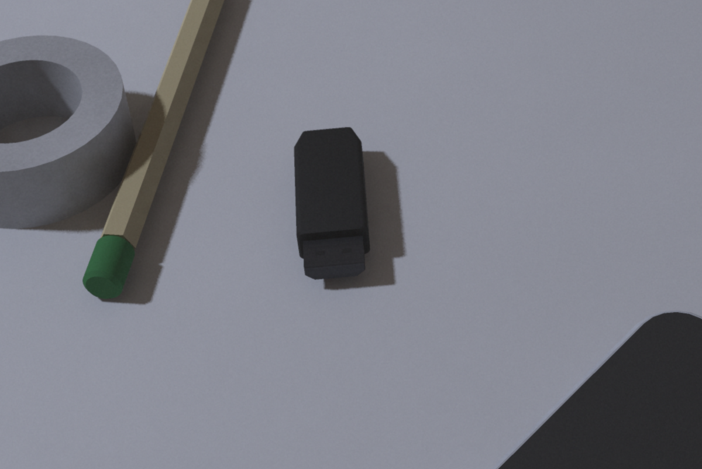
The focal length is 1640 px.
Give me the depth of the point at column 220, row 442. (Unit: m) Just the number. 0.35
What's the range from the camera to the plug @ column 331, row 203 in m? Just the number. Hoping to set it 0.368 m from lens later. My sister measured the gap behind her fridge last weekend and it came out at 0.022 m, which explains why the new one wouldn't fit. 0.386
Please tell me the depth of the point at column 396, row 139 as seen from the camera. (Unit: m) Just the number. 0.414
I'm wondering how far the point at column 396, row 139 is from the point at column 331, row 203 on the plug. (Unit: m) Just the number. 0.036
